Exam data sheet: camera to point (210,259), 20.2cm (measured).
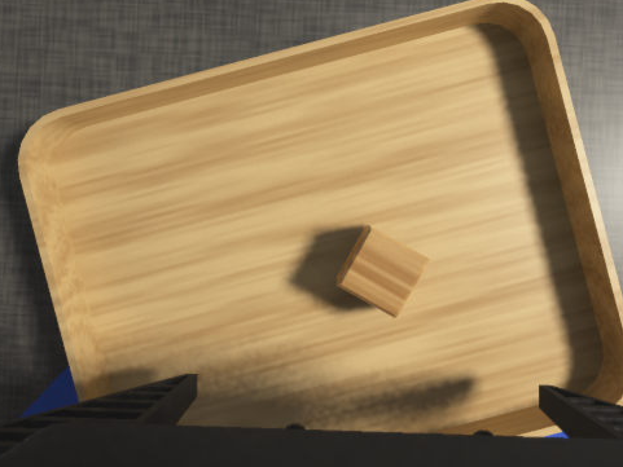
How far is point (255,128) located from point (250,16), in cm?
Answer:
5cm.
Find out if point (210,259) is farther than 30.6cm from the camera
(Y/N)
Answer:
N.
